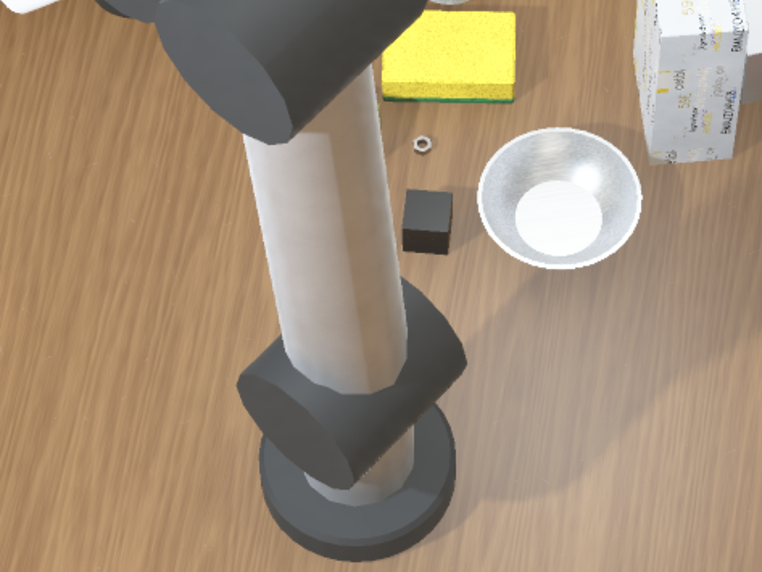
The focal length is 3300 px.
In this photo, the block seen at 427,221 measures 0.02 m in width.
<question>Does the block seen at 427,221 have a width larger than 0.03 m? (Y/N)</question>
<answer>N</answer>
